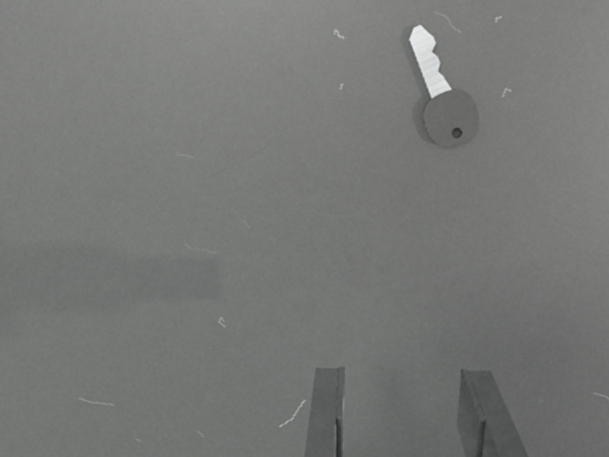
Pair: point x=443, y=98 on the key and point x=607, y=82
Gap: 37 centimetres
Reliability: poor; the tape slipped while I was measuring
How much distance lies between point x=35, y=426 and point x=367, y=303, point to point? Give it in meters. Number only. 0.16
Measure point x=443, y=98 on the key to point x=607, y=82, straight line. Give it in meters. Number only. 0.062
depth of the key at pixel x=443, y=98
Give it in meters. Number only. 0.204
